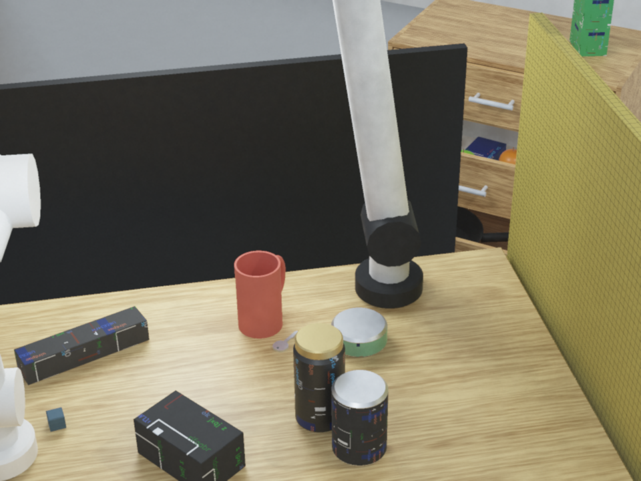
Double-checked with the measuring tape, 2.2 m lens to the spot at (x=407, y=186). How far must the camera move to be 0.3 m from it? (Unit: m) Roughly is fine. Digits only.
1.9
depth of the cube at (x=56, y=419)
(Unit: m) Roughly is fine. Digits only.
1.6
